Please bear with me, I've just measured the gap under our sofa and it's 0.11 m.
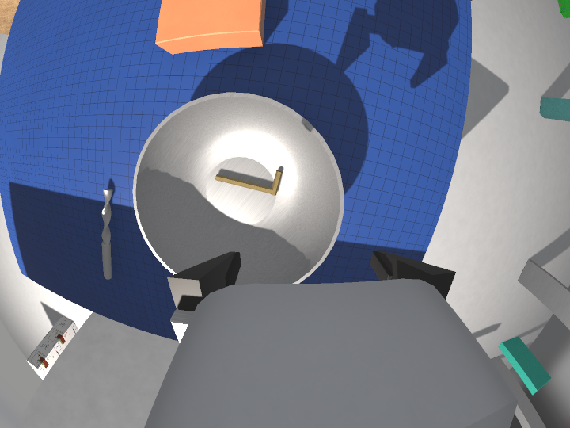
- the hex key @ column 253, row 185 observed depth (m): 0.198
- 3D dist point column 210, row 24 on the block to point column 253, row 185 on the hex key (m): 0.138
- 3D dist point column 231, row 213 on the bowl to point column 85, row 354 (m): 0.635
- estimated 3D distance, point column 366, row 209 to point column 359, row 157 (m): 0.051
